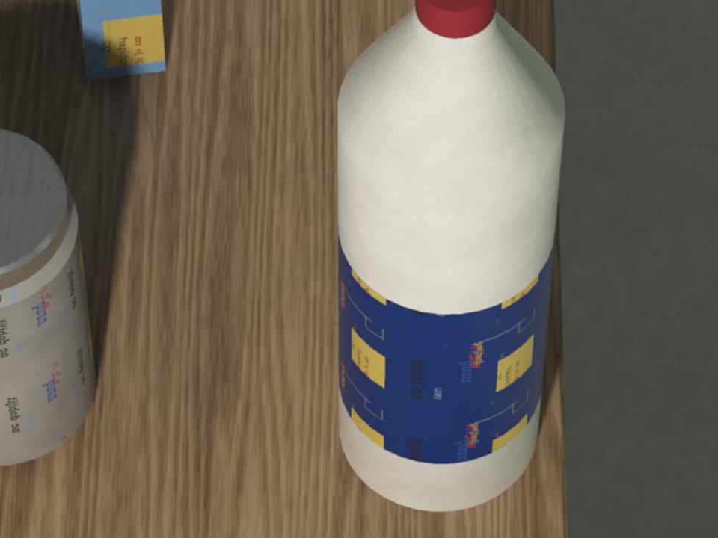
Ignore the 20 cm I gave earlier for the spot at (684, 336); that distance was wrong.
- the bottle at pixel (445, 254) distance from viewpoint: 134 cm
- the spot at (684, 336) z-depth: 247 cm
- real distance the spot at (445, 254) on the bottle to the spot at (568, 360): 112 cm
